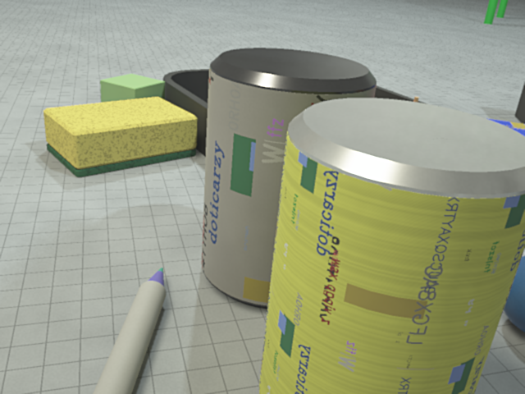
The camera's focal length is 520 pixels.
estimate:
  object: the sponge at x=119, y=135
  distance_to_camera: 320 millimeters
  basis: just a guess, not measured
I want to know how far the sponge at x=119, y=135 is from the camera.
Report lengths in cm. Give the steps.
True span: about 11.2 cm
Edge pixels: (47, 144), (196, 129)
Apparent span = sqrt((196 - 47)^2 + (144 - 129)^2) = 150 px
Depth = focal length * true span / apparent span = 520 * 11.2 / 150 = 38.8 cm
